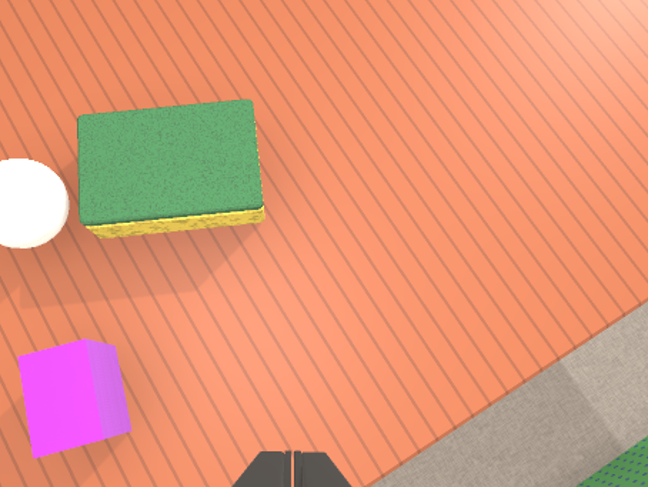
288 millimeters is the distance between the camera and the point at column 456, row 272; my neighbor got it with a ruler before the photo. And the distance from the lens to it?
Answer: The camera is 288 millimeters from the point at column 456, row 272.
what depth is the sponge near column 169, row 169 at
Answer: The camera is 261 millimeters from the sponge near column 169, row 169.
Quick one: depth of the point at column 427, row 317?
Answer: That's 281 millimeters.
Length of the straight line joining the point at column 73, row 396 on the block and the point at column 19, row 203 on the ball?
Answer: It comes to 89 millimeters.
